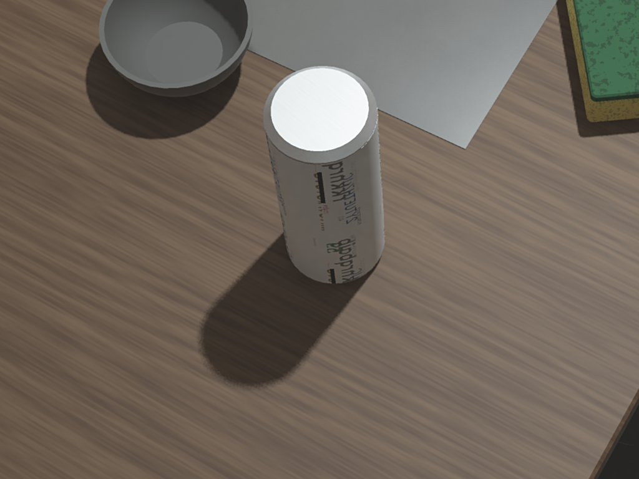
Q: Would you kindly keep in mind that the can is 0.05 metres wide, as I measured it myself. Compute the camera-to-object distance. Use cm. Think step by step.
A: True size = 5.0 cm (given)
Opposite edges: (274, 178), (380, 171)
Size in pixels = sqrt((380 - 274)^2 + (178 - 171)^2) = 106 px
Focal length: about 1500 px
Depth = focal length * true size / size in pixels = 1500 * 5.0 / 106 = 70.8 cm
